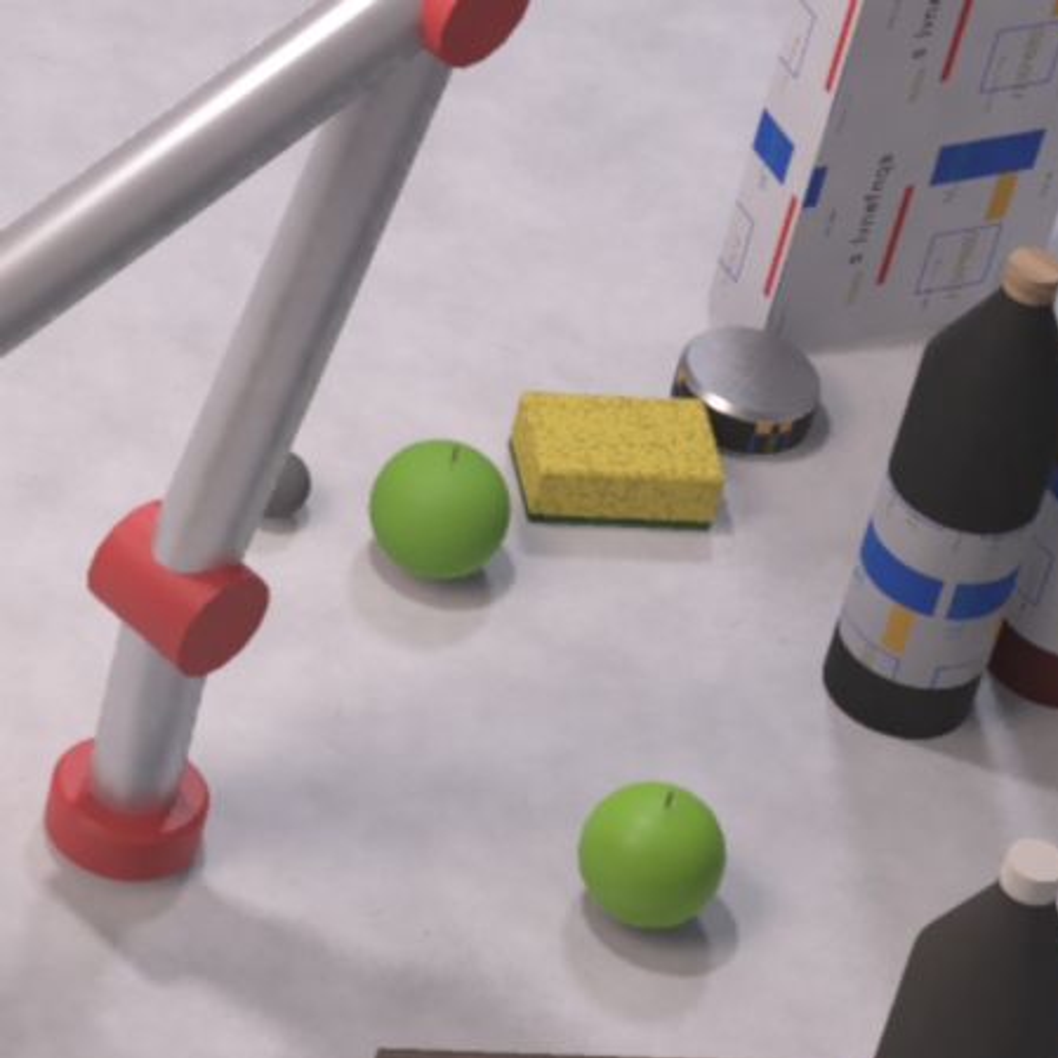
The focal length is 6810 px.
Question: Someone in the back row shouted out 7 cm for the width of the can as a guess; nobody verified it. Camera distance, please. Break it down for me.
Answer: Real span ≈ 8.2 cm
Edge pixels: (678, 372), (814, 411)
Span in the image = √((814 − 678)² + (411 − 372)²) = 141 px
Depth = focal length × real span / span in the image = 6810 × 8.2 / 141 = 396.0 cm
